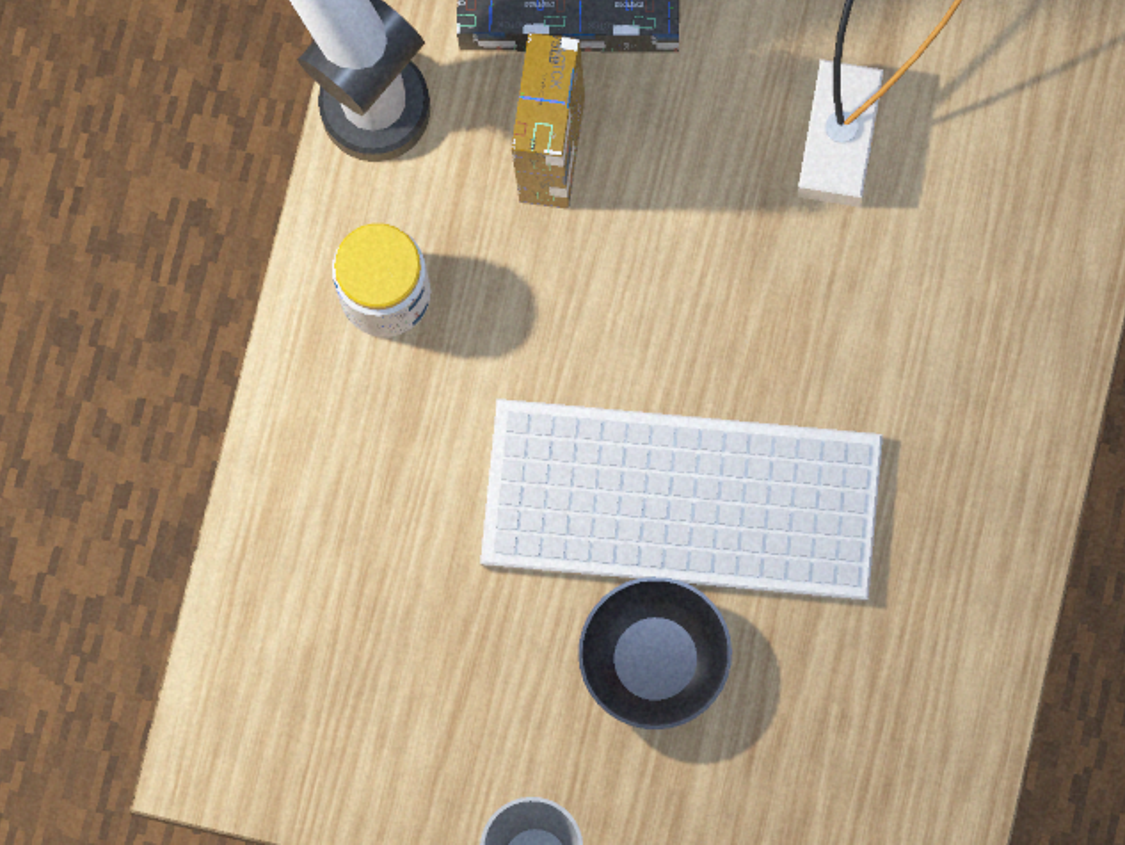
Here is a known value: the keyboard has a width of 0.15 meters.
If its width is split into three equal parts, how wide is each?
0.05 meters
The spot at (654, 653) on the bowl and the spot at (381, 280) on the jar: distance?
~0.43 meters
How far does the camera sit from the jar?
~5.21 meters
